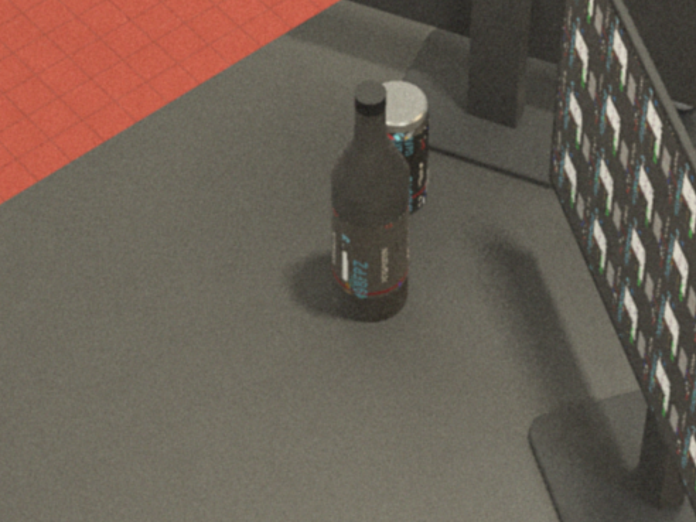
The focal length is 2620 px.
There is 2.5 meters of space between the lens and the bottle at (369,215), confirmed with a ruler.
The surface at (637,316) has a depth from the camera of 2.4 meters.
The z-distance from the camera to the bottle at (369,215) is 2.5 meters.
